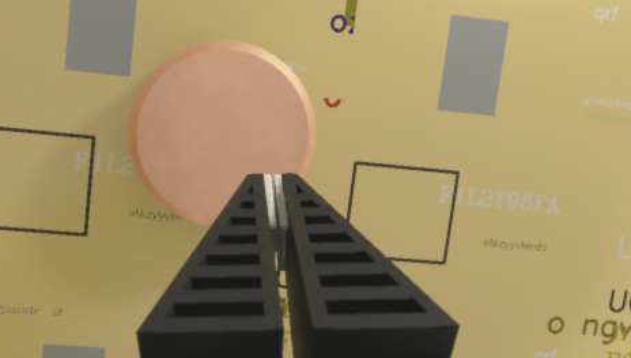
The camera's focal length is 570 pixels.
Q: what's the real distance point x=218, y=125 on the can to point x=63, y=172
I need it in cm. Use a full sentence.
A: Going straight from point x=218, y=125 on the can to point x=63, y=172 covers 8.7 cm.
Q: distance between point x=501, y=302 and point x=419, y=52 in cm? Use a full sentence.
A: Point x=501, y=302 and point x=419, y=52 are 14.6 cm apart.
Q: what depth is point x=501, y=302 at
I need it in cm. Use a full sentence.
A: The scene depth at point x=501, y=302 is 33.7 cm.
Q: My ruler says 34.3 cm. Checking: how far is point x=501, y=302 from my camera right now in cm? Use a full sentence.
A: In camera coordinates, point x=501, y=302 has a depth of 34.3 cm.
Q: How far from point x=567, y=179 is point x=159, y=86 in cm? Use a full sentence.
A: The direct distance between point x=159, y=86 and point x=567, y=179 works out to 23 cm.
